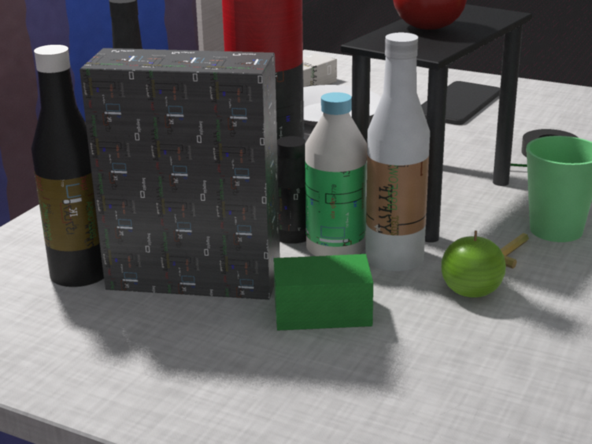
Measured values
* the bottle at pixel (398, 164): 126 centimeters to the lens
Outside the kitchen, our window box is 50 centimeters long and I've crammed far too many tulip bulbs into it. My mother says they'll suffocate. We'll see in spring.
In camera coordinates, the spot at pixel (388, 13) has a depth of 596 centimeters.
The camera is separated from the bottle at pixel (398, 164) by 126 centimeters.
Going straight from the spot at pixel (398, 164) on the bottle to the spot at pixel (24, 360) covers 52 centimeters.
